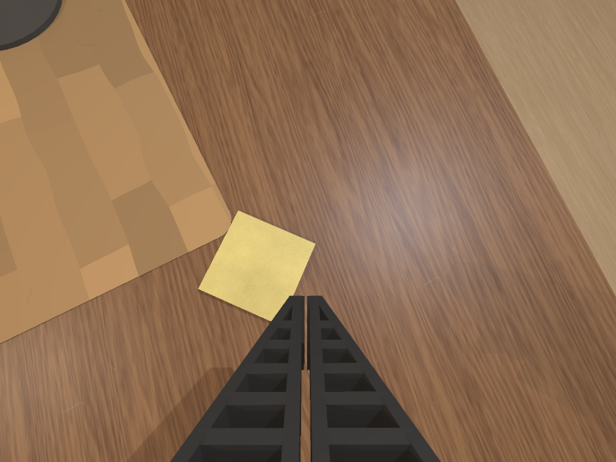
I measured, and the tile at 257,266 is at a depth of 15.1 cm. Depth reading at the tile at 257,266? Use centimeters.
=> The stated value is 15.1 cm.
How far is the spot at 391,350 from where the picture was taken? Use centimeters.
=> The depth is 14.8 cm.
